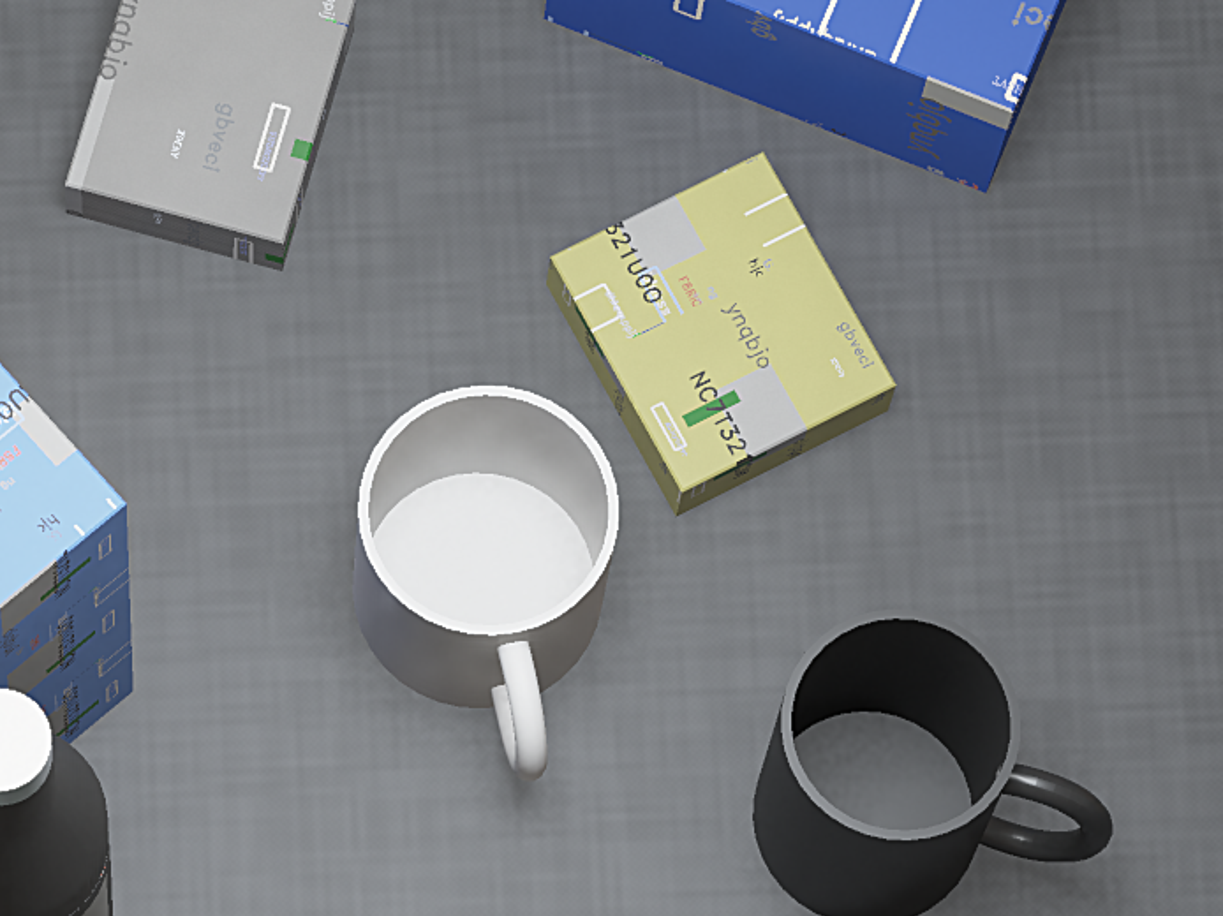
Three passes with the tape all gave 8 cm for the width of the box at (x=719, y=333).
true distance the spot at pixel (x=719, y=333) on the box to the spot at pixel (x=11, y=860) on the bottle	33 cm
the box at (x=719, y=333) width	8 cm
